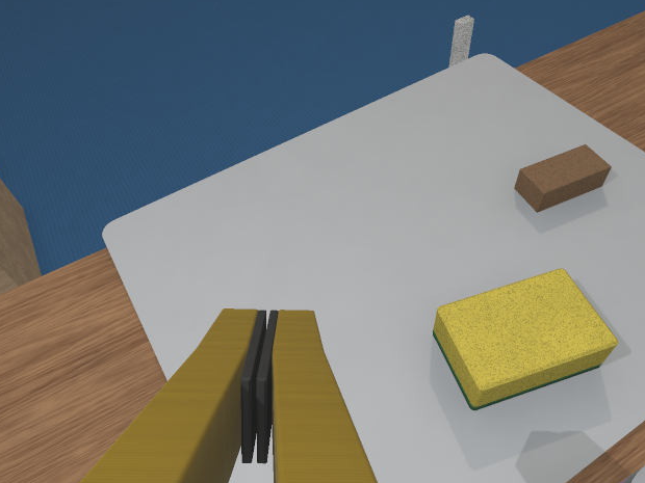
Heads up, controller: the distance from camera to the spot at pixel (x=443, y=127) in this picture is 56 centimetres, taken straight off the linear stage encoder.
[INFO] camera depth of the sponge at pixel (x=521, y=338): 36 centimetres
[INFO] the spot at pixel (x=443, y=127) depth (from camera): 56 centimetres
